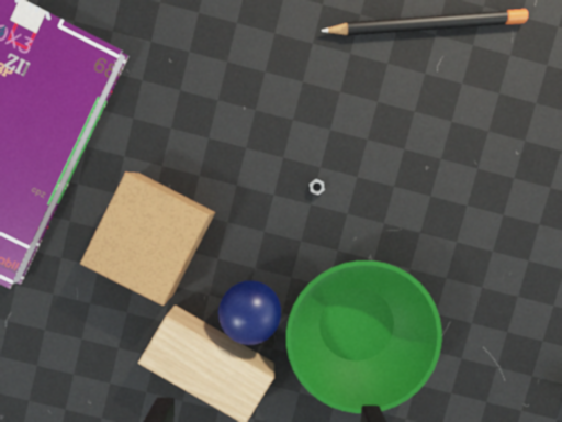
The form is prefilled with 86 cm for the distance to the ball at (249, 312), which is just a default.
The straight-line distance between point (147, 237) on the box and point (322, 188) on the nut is 12 cm.
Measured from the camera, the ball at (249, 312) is 27 cm away.
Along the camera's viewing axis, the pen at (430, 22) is 29 cm out.
